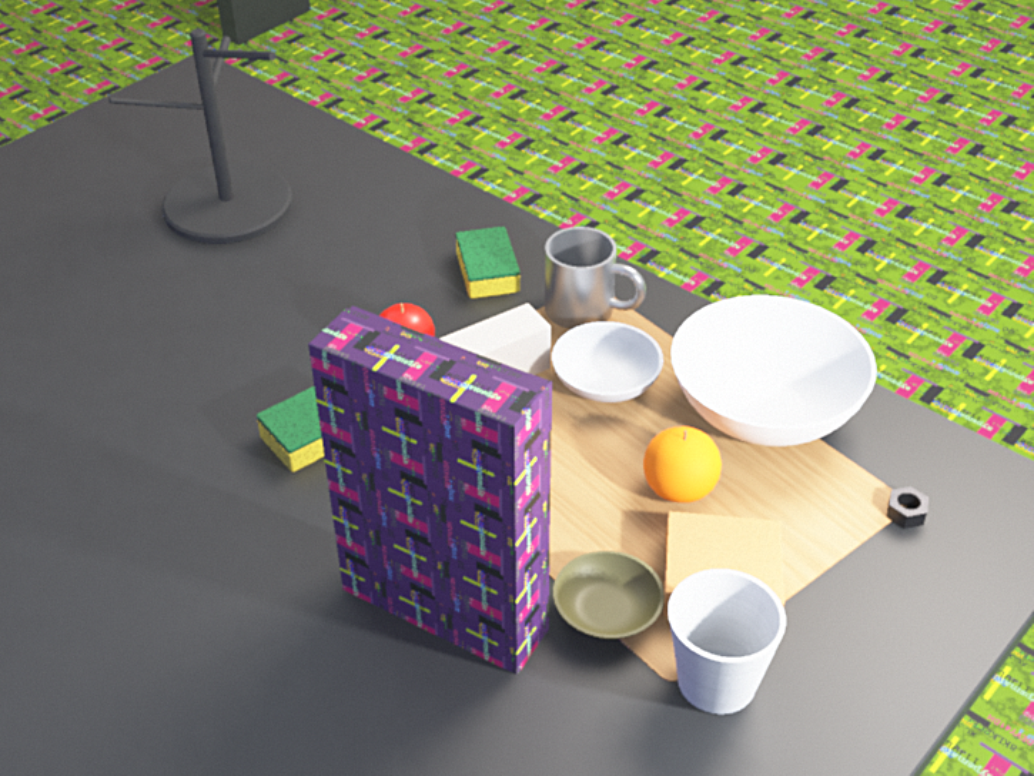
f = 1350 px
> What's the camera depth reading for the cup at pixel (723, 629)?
108.2 centimeters
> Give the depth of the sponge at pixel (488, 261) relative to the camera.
145.8 centimeters
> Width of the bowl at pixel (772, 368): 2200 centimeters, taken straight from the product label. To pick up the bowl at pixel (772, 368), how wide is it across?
That 2200 centimeters doesn't fit this picture. I'd estimate 18.4 centimeters.
